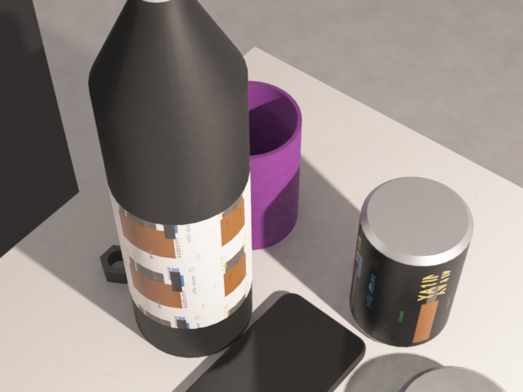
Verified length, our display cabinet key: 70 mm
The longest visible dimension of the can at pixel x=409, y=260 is 126 mm.
